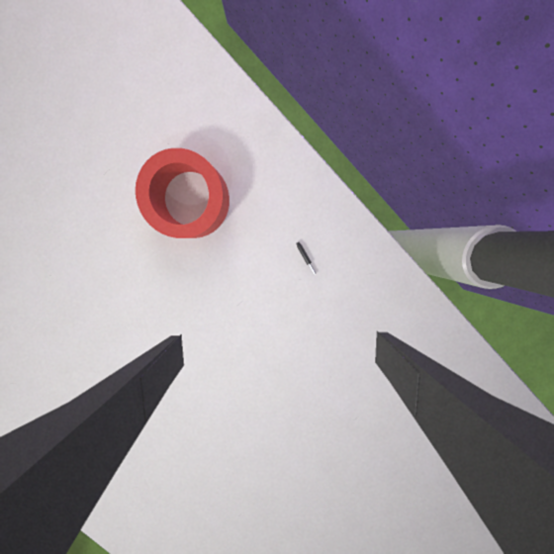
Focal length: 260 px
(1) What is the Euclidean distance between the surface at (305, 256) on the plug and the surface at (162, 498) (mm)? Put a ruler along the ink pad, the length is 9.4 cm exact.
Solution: 484
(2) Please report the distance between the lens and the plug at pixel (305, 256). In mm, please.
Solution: 381
